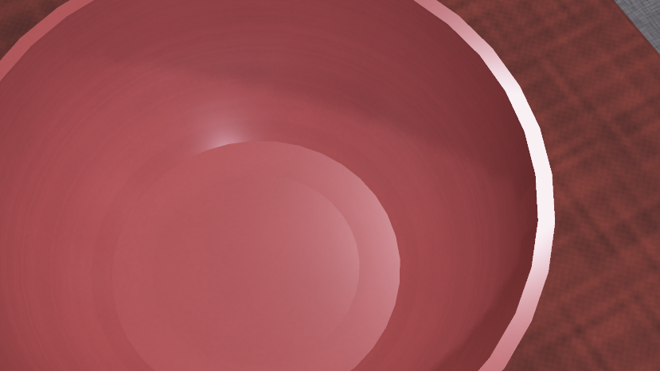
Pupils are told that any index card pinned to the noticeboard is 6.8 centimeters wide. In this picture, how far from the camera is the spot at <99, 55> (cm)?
About 24.2 cm.
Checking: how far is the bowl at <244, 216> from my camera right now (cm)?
The bowl at <244, 216> sits about 24.9 cm away.
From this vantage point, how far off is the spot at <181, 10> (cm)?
24.5 cm.
